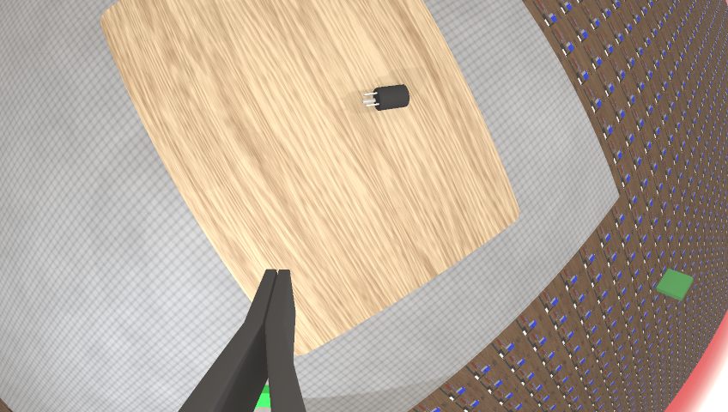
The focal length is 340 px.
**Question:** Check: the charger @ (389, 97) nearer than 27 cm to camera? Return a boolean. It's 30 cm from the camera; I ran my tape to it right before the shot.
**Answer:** False.

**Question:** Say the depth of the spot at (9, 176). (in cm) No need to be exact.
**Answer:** 24 cm.

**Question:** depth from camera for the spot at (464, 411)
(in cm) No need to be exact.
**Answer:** 117 cm.

